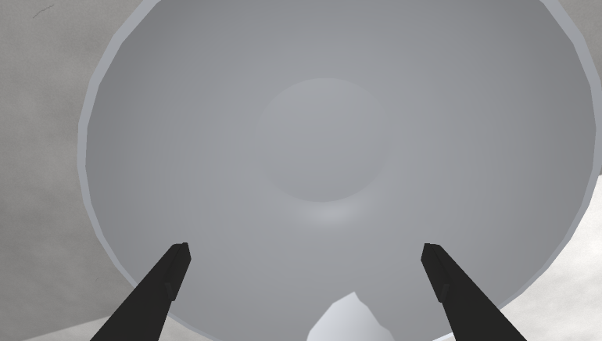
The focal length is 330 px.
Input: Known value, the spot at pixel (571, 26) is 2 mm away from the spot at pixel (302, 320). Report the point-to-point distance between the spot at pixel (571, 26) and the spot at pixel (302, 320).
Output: Roughly 182 mm. The 2 mm figure must have the wrong number or unit.
